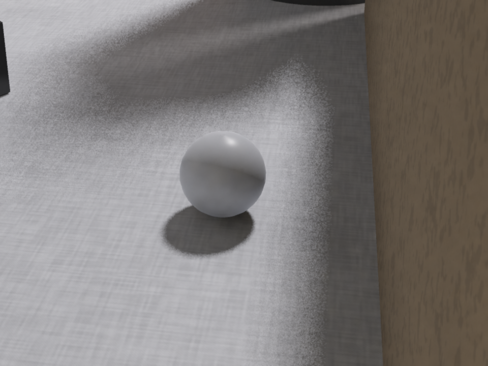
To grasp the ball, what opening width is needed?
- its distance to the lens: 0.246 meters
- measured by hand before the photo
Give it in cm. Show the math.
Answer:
Depth ≈ 24.6 cm, as given
Edges: (179, 174), (265, 174)
Apparent span = 265 - 179 = 86 px
Focal length ≈ 860 px
Physical span = depth · apparent span / focal length = 24.6 · 86 / 860 = 2.5 cm
